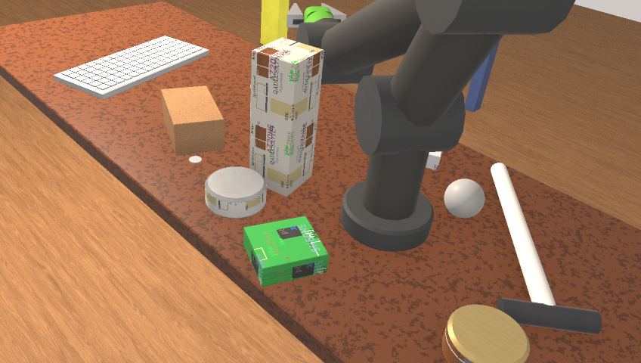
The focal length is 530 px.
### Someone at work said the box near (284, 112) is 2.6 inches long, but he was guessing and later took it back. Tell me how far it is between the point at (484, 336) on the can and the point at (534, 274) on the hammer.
5.8 inches

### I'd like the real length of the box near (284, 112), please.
8.5 inches

